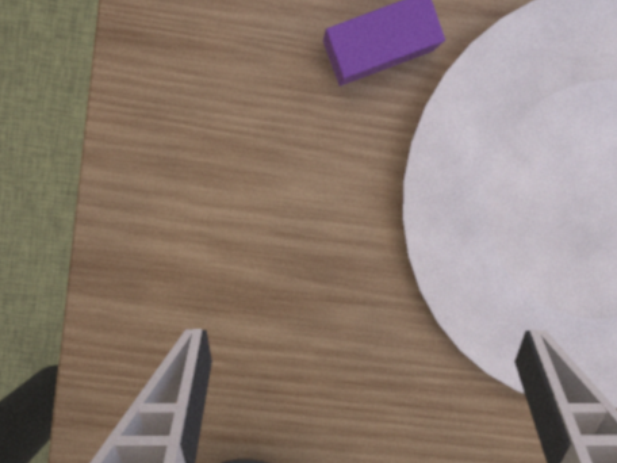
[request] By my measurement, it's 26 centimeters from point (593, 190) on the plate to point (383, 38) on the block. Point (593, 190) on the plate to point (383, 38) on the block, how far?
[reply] 26 centimeters
